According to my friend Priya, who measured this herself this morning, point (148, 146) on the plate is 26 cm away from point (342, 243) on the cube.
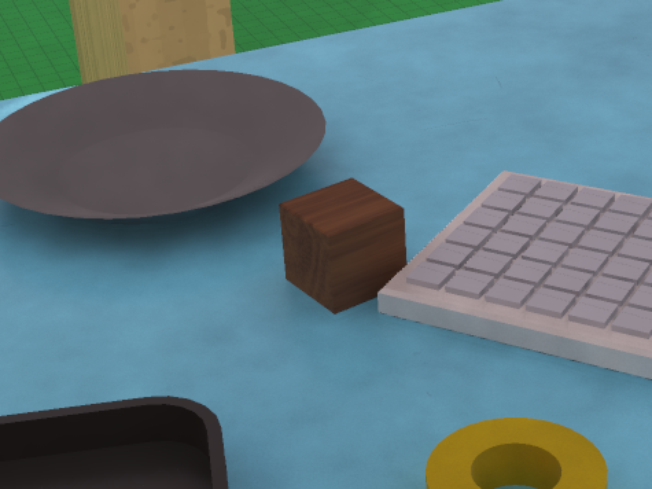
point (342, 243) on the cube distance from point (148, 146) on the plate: 26 cm
